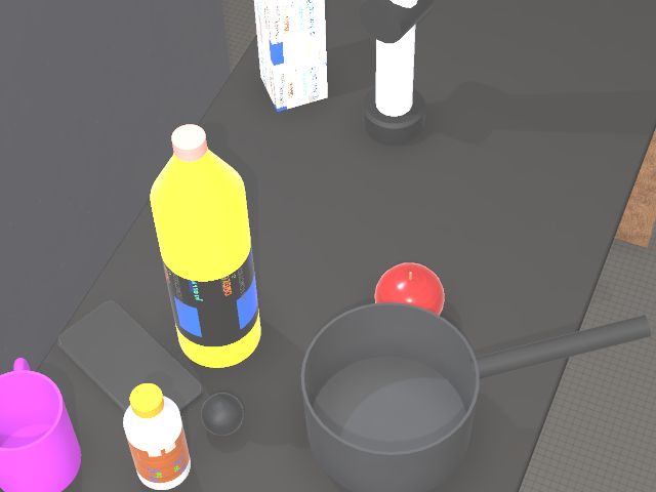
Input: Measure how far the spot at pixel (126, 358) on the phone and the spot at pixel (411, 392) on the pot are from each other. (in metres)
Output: Just about 0.3 meters.
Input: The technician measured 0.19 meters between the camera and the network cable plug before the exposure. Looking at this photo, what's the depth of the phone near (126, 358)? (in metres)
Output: I'd say 1.38 meters.
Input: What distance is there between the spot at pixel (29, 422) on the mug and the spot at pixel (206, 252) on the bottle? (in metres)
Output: About 0.28 meters, straight-line.
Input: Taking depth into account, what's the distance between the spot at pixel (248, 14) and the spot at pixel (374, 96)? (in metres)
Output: 1.23 meters
